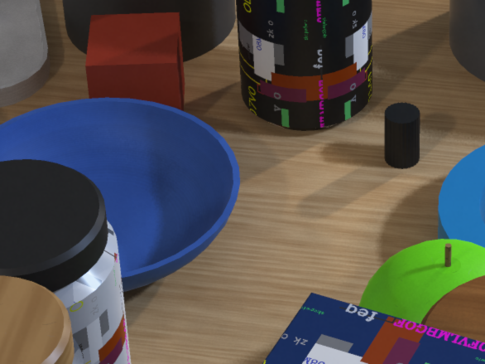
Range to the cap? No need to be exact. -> 92 cm from the camera.
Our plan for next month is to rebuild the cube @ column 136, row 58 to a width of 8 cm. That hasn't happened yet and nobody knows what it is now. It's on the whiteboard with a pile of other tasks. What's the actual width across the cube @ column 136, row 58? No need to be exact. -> 5 cm
